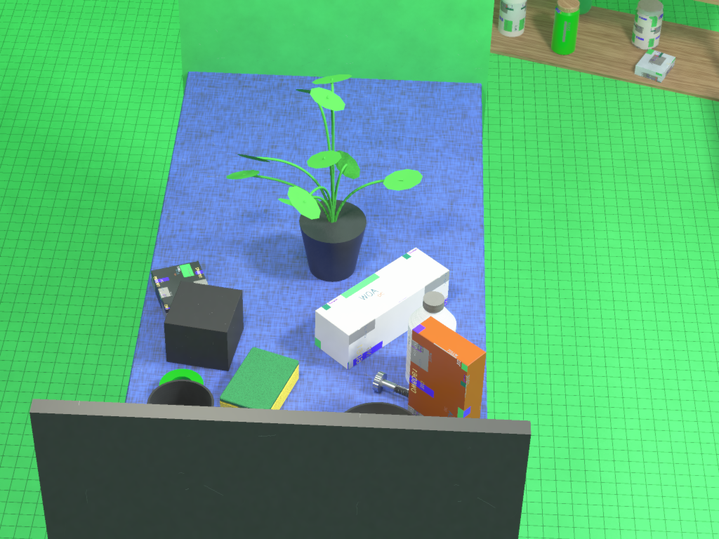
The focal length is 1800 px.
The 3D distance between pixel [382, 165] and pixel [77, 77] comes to 163 cm.
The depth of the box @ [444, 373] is 240 cm.
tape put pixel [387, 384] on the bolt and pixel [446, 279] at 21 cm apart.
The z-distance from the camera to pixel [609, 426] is 359 cm.
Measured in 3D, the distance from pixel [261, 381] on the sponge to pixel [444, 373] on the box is 28 cm.
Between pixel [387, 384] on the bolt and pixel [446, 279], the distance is 21 cm.
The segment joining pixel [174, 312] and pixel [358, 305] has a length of 27 cm.
